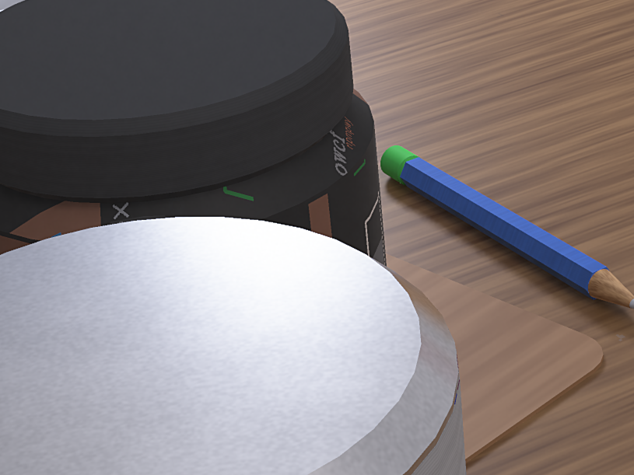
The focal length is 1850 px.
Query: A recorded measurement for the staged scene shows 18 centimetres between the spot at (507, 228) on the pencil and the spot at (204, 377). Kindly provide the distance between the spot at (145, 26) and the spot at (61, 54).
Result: 1.2 centimetres
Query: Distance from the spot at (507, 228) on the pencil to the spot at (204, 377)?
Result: 18 centimetres
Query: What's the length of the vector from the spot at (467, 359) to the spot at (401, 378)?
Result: 15 centimetres
